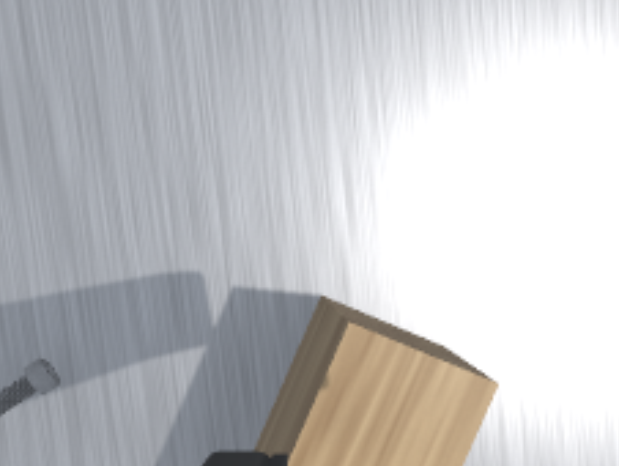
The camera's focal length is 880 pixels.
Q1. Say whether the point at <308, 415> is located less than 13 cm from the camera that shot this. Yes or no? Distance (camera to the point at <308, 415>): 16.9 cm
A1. No.

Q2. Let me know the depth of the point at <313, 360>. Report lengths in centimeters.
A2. 18.5 cm.

